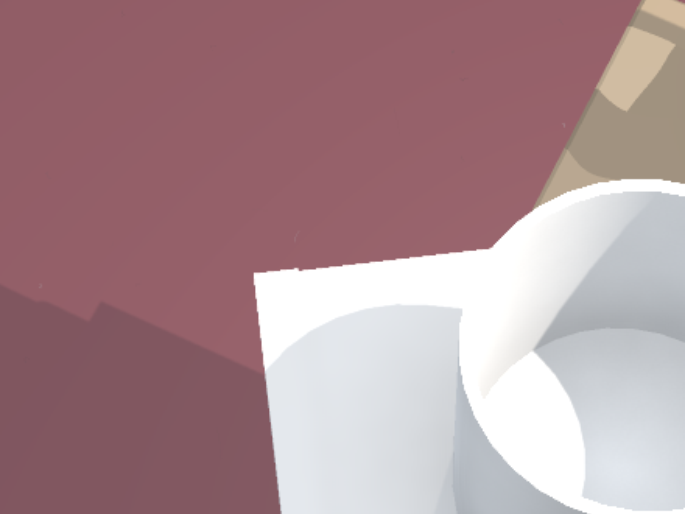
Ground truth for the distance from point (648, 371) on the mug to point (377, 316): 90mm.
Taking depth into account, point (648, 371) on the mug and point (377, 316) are 90mm apart.
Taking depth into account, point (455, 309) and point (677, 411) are 81mm apart.
